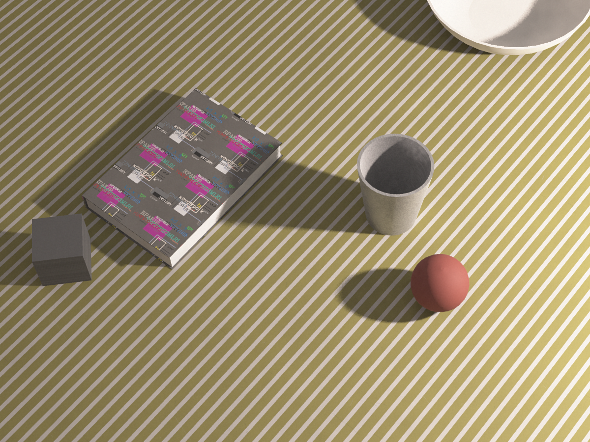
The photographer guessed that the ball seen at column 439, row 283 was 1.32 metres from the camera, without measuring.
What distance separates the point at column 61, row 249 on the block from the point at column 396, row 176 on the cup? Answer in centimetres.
Approx. 34.5 cm.

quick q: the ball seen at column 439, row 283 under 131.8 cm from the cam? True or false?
True.

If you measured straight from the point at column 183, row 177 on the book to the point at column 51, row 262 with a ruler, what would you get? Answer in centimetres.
Approx. 16.6 cm.

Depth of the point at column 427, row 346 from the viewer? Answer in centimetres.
Approx. 108.4 cm.

